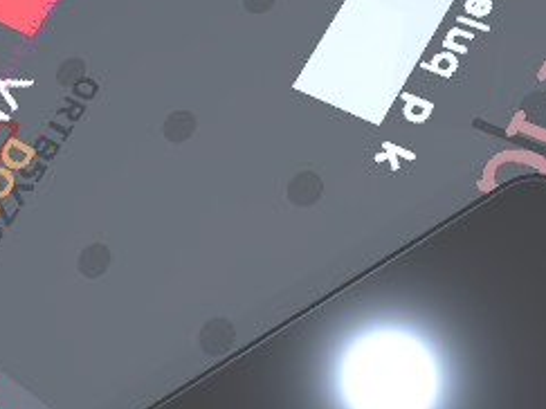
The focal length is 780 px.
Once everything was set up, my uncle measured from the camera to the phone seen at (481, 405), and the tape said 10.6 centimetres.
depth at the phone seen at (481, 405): 10.6 centimetres.
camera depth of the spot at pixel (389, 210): 12.8 centimetres.
